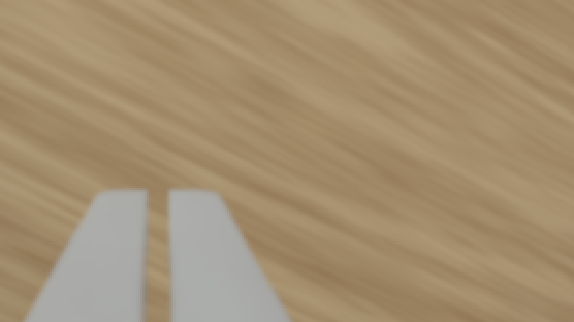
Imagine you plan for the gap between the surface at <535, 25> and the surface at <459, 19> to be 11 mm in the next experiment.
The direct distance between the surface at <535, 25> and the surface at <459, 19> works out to 22 mm.
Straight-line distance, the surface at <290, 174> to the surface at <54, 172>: 69 mm.
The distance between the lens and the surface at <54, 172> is 233 mm.
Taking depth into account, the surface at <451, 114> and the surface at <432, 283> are 56 mm apart.
